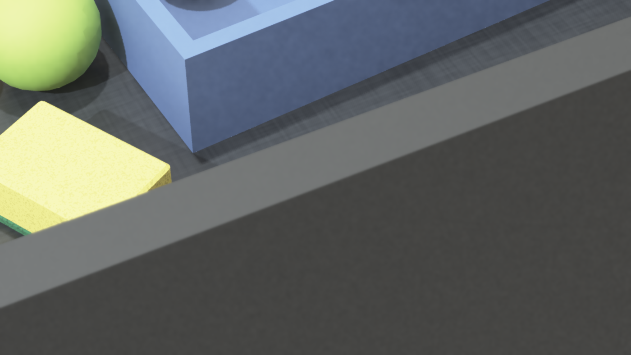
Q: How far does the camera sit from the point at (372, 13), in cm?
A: ~78.5 centimeters
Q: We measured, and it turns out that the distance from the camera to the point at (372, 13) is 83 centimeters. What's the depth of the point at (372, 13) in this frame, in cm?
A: 83 centimeters
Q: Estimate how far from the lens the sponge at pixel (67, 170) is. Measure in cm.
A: ~75.2 centimeters
